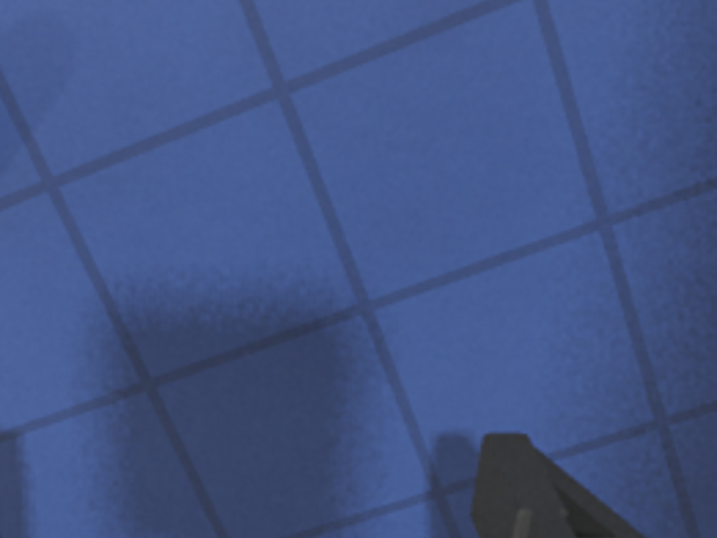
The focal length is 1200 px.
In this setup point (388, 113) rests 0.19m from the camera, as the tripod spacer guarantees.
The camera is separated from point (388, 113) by 0.19m.
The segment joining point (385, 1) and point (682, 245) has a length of 0.06m.
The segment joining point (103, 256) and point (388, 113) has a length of 0.05m.
